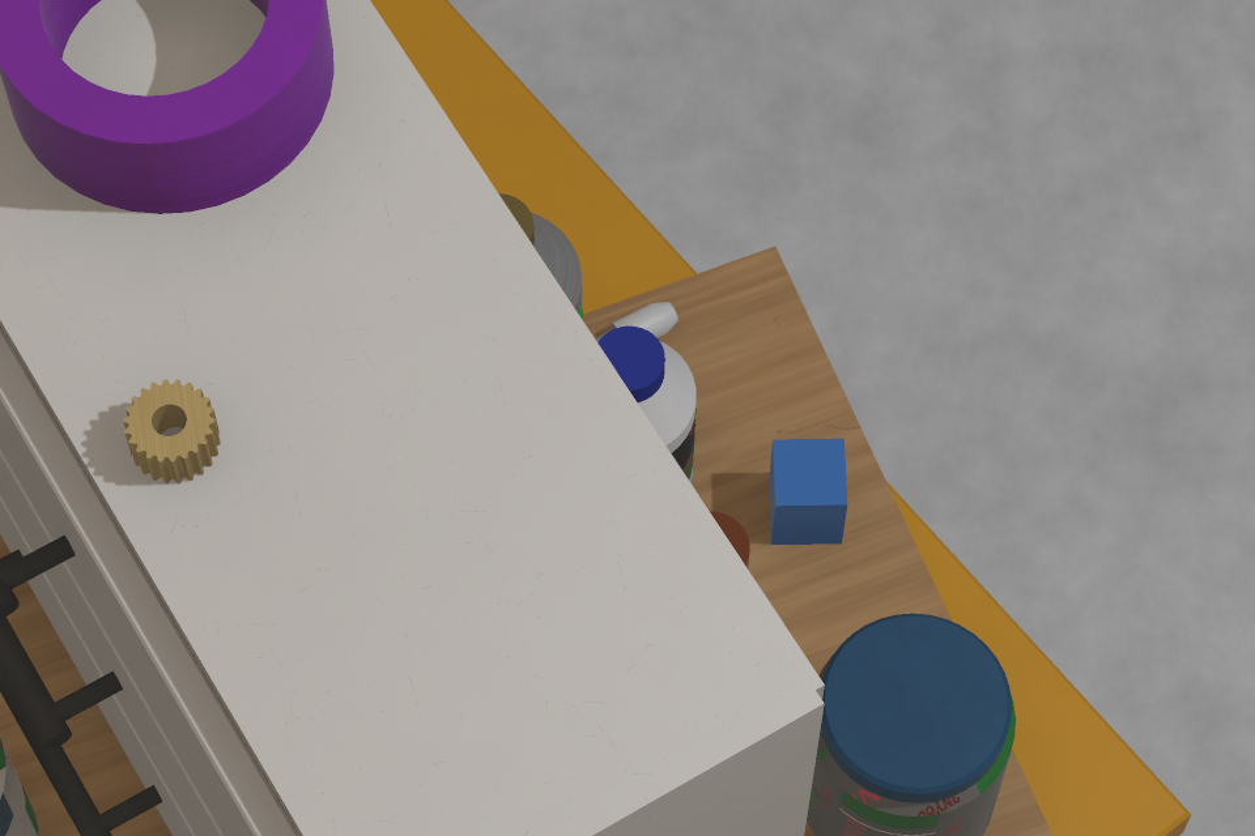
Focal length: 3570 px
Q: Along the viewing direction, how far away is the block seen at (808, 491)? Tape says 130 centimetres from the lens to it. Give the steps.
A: Depth = 130.0 cm, as given
No estimate is needed, so the answer is 130.0 cm.
